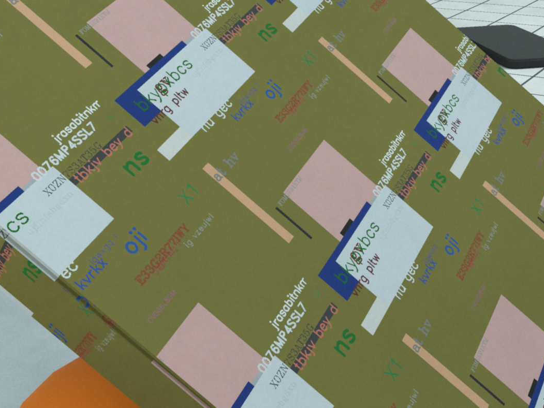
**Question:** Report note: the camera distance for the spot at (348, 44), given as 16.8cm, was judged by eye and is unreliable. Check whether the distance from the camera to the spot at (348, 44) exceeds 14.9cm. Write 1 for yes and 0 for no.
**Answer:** 1

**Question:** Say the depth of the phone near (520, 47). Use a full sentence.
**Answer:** In camera coordinates, the phone near (520, 47) has a depth of 74.6cm.

